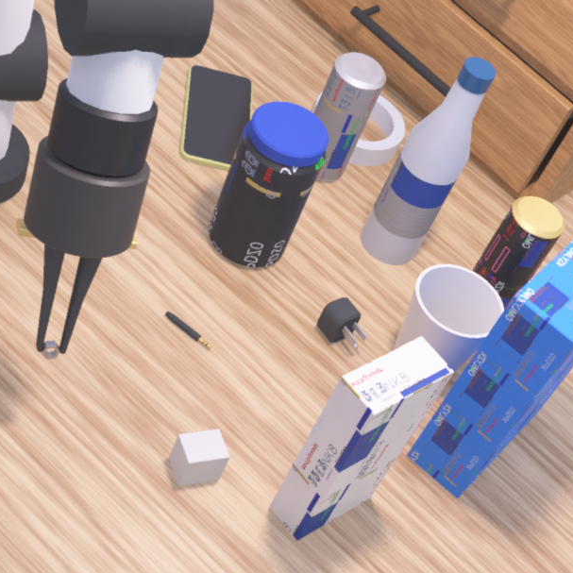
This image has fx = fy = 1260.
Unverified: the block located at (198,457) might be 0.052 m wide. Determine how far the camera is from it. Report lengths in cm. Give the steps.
True span ≈ 4.8 cm
Edge pixels: (170, 461), (227, 452)
Span in the image = √((227 − 170)² + (461 − 452)²) = 58 px
Distance = focal length × true span ÷ span in the image = 1260 × 4.8 ÷ 58 = 104.3 cm
